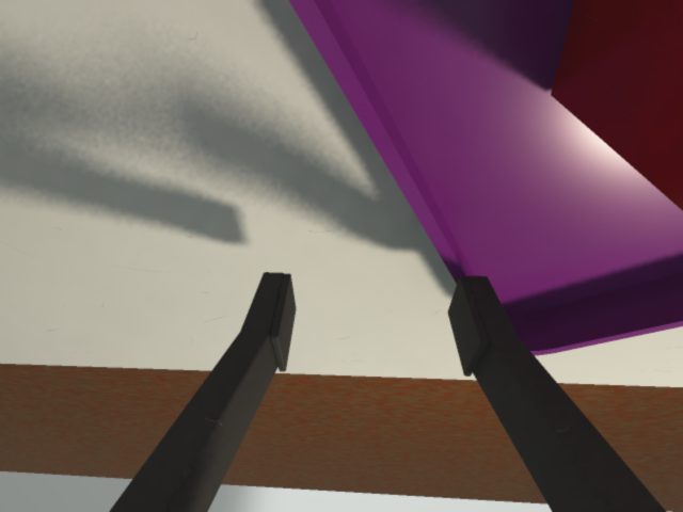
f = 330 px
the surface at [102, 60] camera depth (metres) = 0.098
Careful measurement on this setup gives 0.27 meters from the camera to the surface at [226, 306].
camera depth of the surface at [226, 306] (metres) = 0.27
